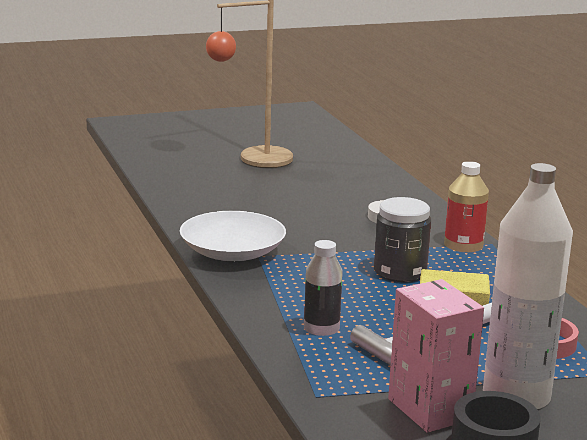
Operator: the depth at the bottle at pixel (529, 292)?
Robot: Close to 1.42 m.
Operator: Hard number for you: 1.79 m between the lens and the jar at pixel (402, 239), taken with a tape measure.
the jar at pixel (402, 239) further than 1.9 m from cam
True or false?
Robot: false
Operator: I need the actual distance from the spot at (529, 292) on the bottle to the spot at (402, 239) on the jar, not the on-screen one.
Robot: It comes to 0.4 m.
